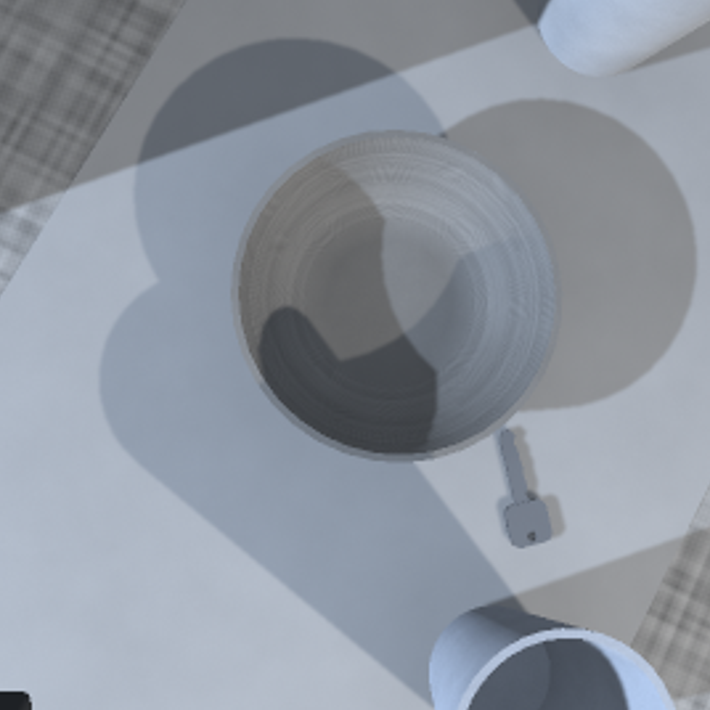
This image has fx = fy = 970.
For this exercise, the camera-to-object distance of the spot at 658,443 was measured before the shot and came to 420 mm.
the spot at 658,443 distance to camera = 420 mm.
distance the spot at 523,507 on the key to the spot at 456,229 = 120 mm.
